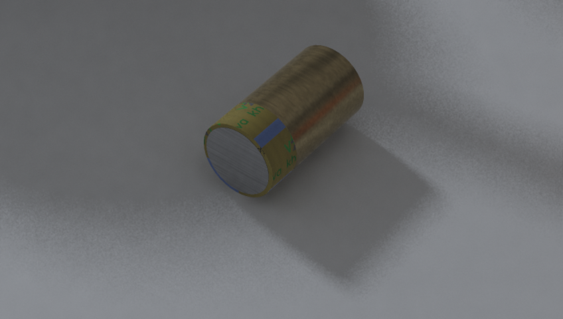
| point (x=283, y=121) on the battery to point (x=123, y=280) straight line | 85 millimeters |
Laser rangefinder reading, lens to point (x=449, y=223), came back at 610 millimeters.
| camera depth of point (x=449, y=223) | 610 millimeters |
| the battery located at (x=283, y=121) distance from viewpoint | 603 millimeters |
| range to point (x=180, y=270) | 586 millimeters |
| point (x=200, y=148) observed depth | 635 millimeters |
